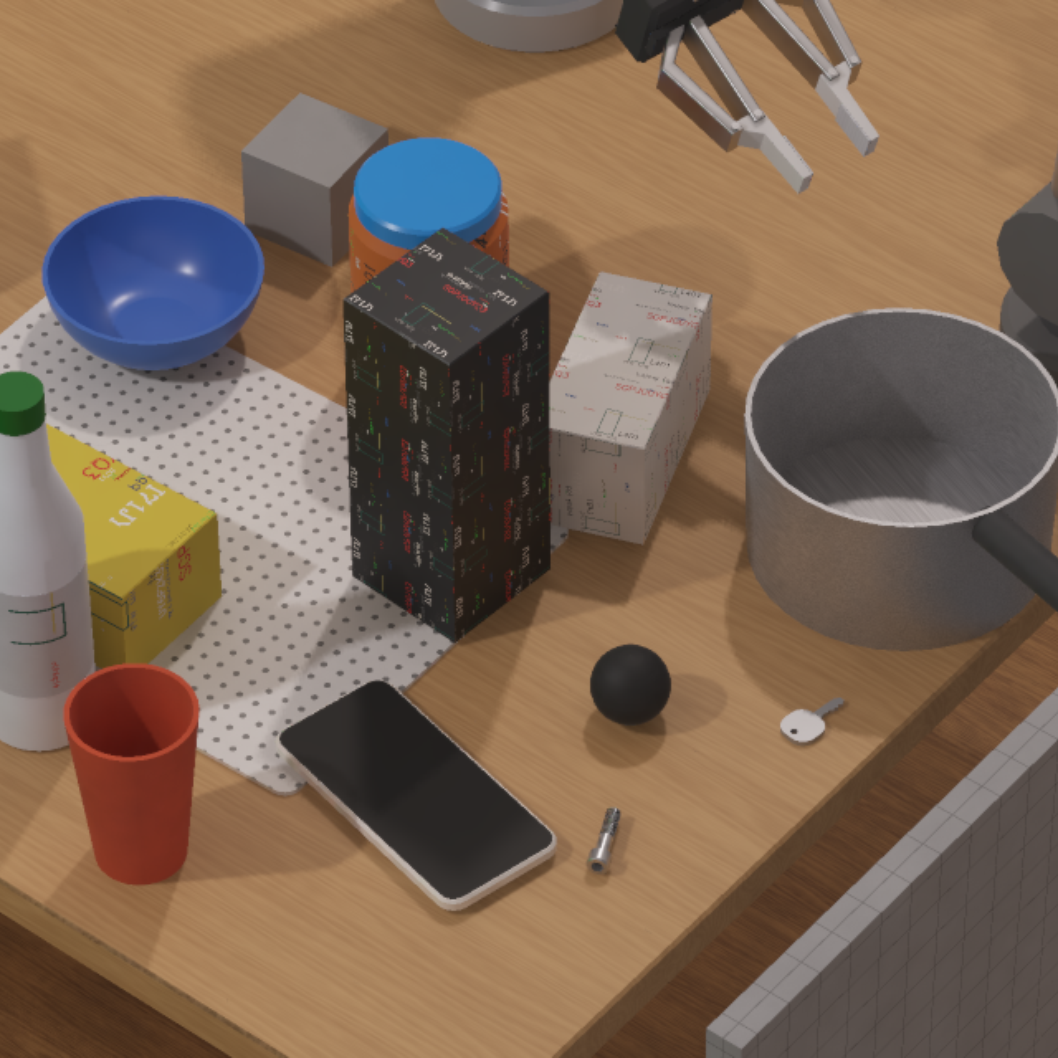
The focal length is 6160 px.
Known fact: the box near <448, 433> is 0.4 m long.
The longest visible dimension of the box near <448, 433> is 0.4 m.
